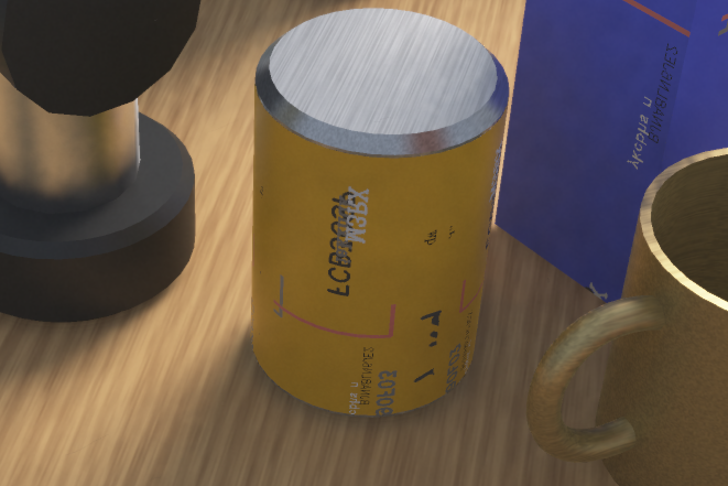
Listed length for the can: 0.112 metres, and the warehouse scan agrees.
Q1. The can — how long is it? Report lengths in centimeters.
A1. 11.2cm

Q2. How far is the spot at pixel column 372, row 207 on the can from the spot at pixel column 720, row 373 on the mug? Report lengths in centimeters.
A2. 9.4cm

